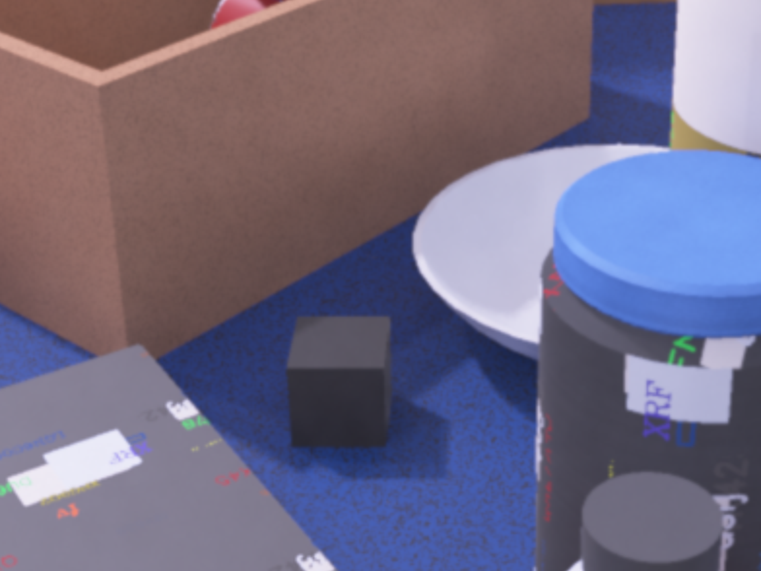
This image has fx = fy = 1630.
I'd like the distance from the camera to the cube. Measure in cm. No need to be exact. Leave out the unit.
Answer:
57
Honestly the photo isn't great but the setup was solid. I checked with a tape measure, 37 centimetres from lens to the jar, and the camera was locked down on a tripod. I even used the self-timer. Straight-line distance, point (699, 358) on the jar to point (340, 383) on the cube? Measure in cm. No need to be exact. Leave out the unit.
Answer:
20
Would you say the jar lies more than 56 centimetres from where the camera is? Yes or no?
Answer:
No
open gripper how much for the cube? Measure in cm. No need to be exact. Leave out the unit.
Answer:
3
